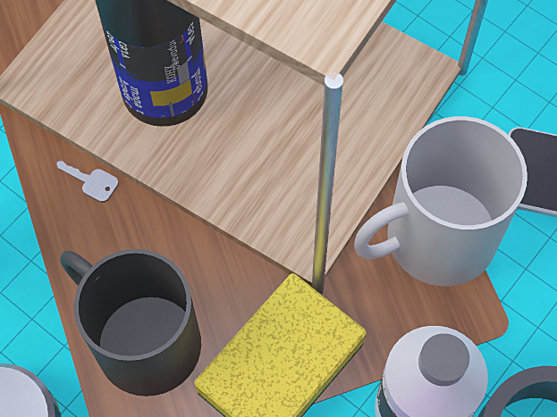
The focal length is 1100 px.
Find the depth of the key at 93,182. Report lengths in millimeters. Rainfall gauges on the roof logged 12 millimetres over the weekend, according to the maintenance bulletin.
866 millimetres

